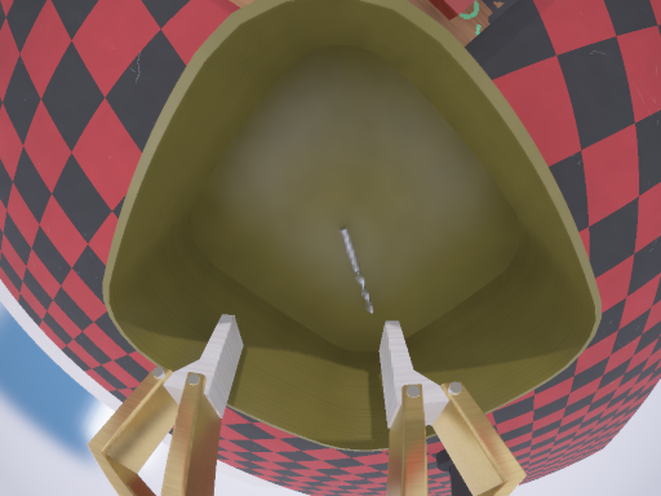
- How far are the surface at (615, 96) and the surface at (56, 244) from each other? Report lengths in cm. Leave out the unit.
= 39.8
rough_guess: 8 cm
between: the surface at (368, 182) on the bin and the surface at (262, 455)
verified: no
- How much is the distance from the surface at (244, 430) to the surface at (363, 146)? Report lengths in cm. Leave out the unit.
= 35.6
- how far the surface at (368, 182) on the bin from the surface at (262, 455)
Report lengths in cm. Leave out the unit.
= 44.7
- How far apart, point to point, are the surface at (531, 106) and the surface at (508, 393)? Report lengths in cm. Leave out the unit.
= 12.7
